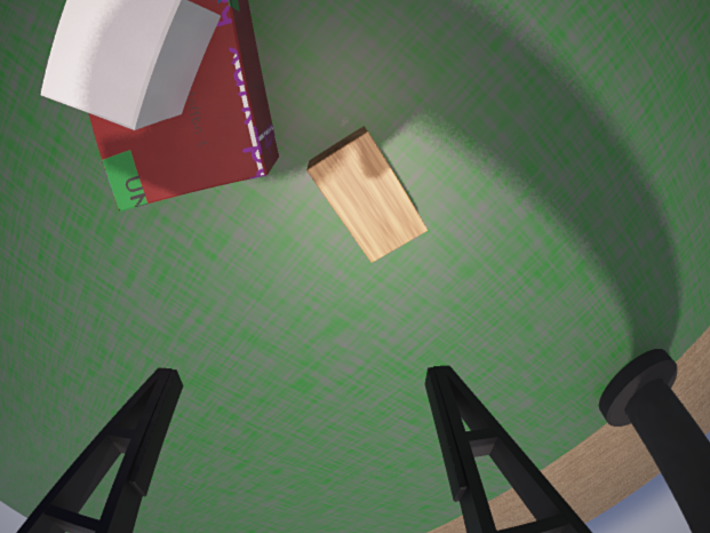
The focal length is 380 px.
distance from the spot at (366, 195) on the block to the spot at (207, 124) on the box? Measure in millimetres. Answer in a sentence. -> The Euclidean distance from the spot at (366, 195) on the block to the spot at (207, 124) on the box measures 75 mm.
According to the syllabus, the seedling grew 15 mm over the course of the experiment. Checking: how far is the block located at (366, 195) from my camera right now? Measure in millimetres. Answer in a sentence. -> The camera sees the block located at (366, 195) at a depth of 165 mm.
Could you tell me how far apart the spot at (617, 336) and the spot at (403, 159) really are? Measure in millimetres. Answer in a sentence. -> The Euclidean distance from the spot at (617, 336) to the spot at (403, 159) measures 232 mm.
